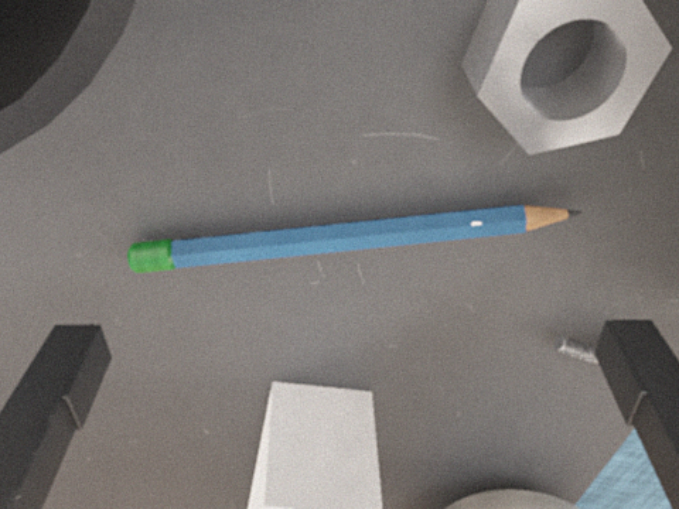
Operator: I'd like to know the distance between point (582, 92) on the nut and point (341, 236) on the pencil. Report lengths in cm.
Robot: 6.4
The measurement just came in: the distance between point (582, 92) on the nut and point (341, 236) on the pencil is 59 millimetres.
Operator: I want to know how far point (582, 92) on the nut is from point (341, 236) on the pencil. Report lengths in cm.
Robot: 5.9
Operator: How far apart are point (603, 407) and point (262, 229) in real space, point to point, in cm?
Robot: 12.7
